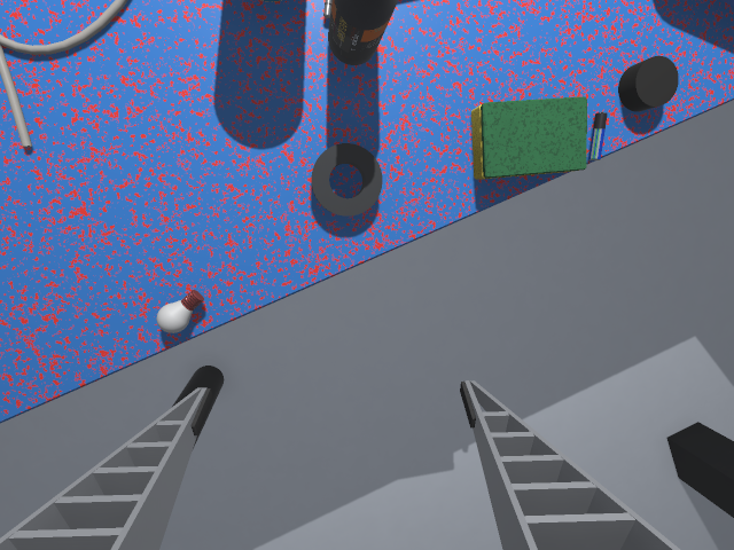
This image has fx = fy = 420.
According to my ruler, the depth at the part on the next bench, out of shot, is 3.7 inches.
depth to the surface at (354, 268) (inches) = 49.3
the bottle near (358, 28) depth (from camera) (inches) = 11.6
